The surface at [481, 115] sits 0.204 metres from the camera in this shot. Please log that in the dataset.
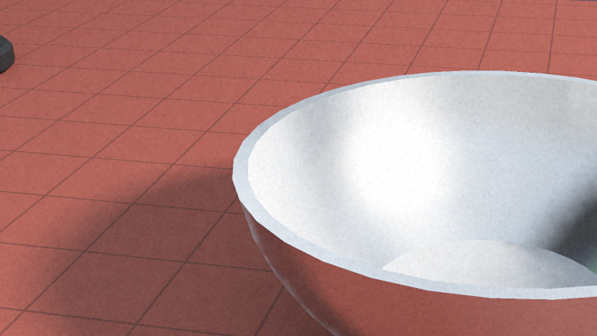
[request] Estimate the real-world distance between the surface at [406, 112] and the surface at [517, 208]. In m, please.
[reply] 0.034 metres
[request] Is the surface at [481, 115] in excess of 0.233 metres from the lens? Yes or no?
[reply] no
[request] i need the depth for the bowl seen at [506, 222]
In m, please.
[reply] 0.198 metres
